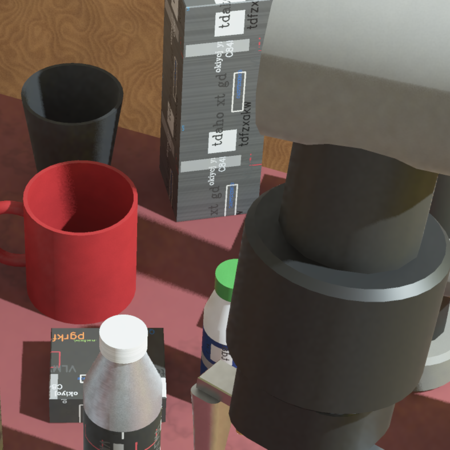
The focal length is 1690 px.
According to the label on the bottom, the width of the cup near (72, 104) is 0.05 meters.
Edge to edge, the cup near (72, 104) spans 0.05 meters.
